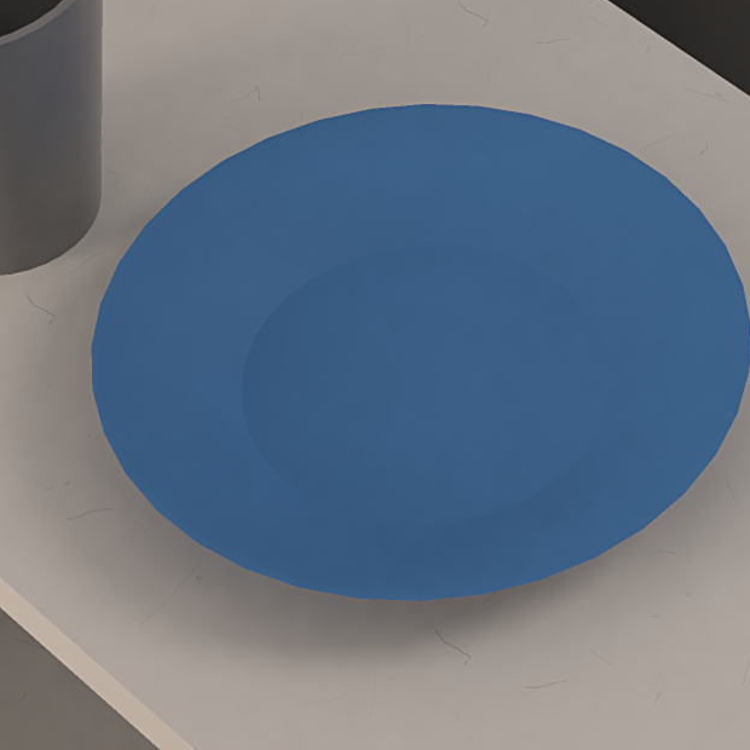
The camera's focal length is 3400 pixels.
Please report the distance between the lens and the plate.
~0.99 m.

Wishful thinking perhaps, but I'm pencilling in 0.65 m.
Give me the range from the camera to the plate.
~0.99 m.

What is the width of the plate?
~0.19 m.

